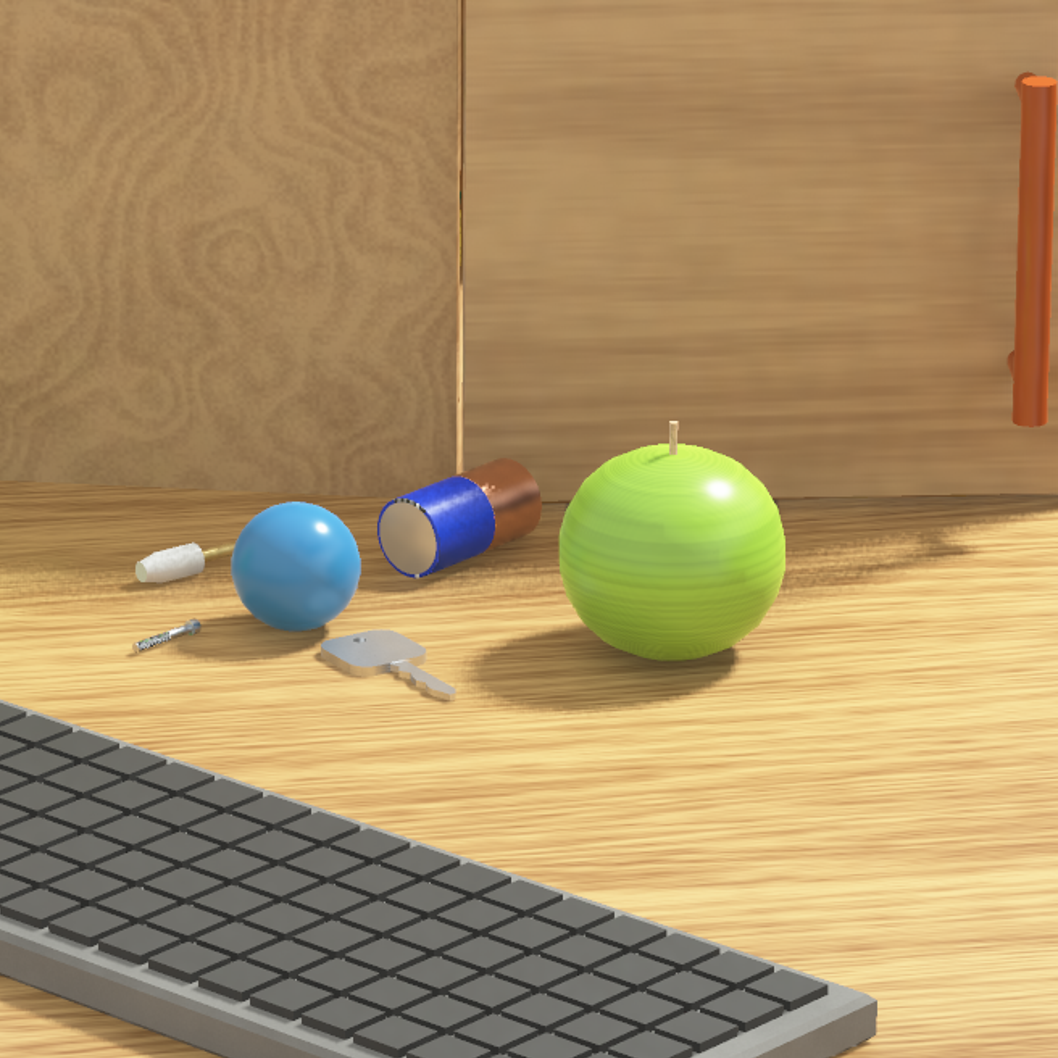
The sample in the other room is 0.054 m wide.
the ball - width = 0.04 m
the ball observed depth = 2.53 m
